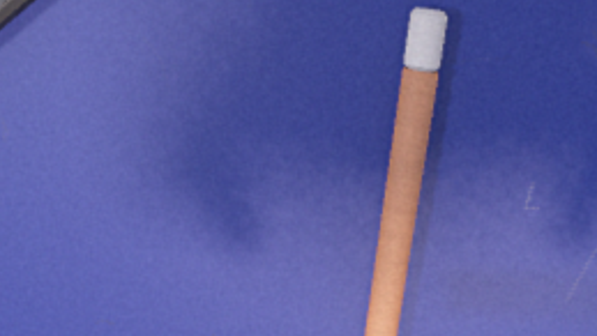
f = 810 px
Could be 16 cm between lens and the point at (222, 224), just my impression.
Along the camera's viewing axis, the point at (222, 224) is 19.2 cm out.
